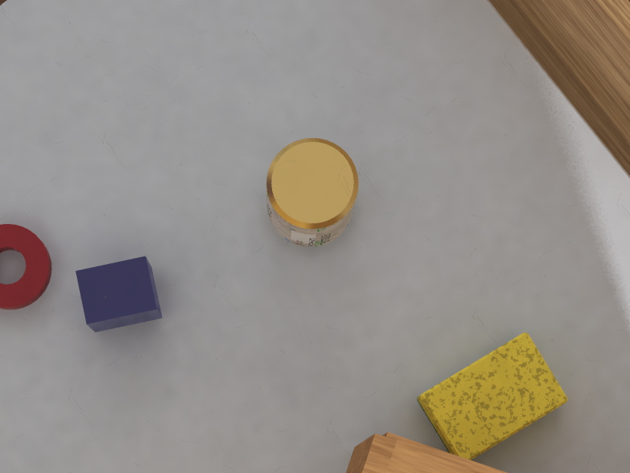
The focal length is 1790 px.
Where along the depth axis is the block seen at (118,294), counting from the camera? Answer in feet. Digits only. 4.8
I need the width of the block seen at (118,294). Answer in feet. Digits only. 0.2
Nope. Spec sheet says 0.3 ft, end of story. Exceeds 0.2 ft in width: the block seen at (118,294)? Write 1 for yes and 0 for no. 1
